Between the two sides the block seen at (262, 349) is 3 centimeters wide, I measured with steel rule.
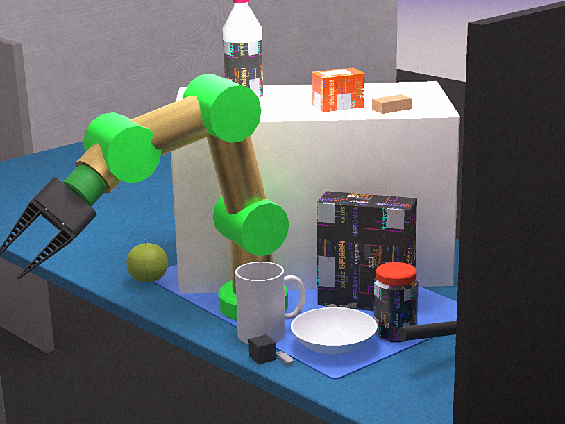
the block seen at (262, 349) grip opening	3 centimeters
